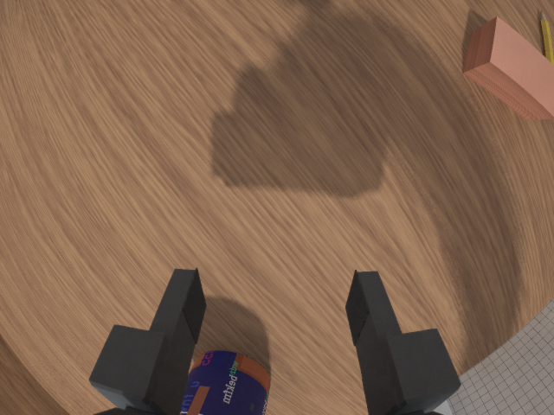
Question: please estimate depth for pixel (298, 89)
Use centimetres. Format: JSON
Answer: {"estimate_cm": 15.6}

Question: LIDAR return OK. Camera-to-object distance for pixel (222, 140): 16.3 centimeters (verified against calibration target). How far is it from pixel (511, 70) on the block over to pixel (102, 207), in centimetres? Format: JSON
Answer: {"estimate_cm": 30.4}

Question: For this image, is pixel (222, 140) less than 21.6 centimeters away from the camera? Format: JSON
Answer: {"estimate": true}

